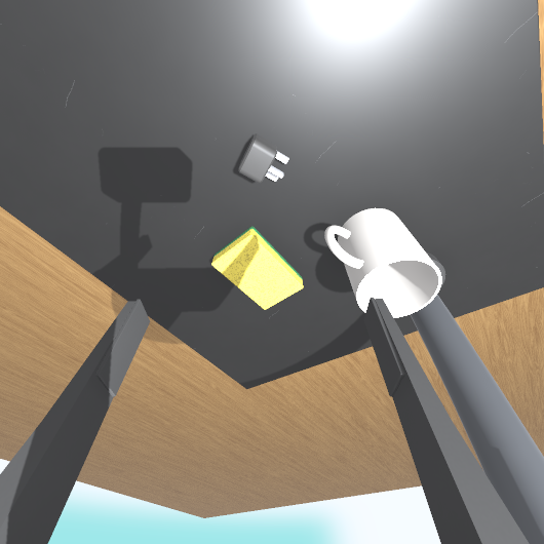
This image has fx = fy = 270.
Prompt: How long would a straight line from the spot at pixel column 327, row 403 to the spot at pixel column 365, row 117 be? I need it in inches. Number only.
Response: 91.3

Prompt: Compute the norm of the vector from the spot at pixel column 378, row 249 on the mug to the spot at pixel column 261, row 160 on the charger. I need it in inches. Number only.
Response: 5.7

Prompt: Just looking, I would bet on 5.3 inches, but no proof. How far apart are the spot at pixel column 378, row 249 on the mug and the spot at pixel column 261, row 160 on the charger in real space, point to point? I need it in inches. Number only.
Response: 5.7

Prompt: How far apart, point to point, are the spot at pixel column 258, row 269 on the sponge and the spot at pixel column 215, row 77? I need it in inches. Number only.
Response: 8.3

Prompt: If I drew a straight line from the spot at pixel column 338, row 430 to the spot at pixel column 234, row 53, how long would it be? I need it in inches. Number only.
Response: 113.9

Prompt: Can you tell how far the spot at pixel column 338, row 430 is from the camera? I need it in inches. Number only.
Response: 99.3

